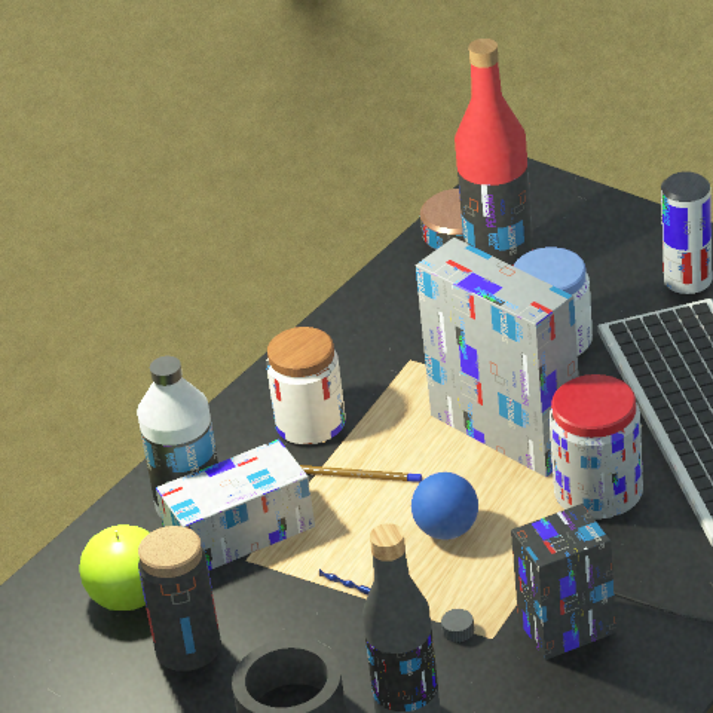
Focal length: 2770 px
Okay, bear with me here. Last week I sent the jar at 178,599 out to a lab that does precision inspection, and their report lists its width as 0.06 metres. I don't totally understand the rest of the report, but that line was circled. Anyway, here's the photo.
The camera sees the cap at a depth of 2.59 metres.
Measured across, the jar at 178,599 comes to 0.06 metres.
